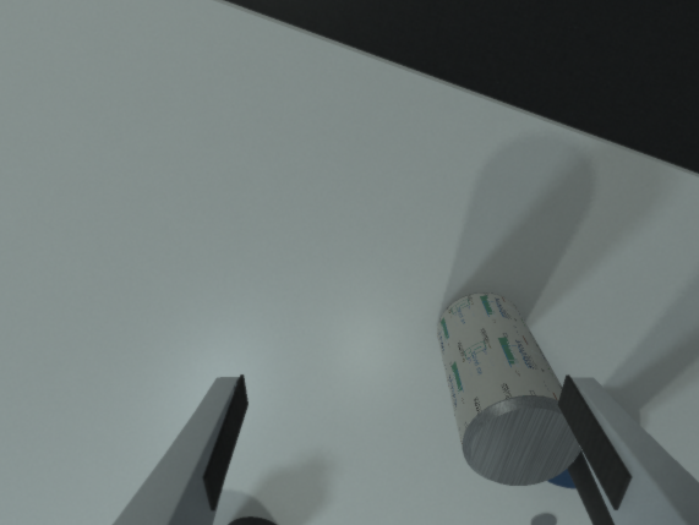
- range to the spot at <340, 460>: 0.412 meters
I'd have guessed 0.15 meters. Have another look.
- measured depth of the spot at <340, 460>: 0.412 meters
